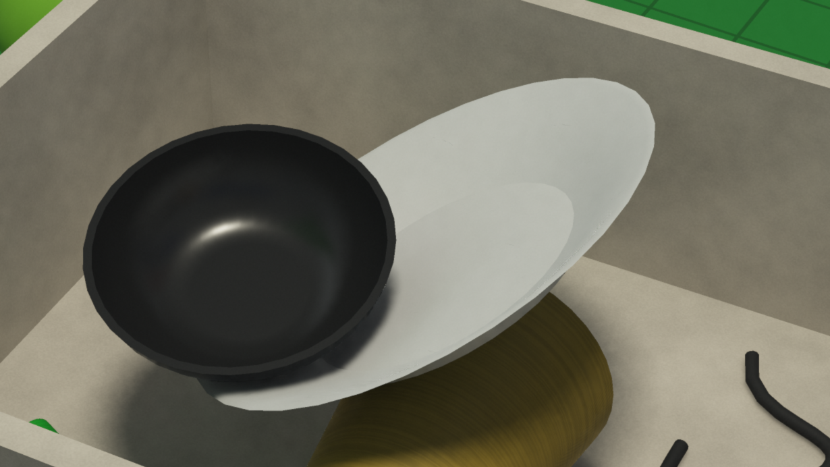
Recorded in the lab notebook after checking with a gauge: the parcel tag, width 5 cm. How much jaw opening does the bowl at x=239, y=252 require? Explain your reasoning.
Depth ≈ 68.5 cm
Opposite edges: (83, 268), (396, 238)
Size in the image = √((396 − 83)² + (268 − 238)²) = 314 px
Focal length ≈ 2020 px
Physical size = depth × size in the image ÷ focal length = 68.5 × 314 ÷ 2020 = 10.6 cm
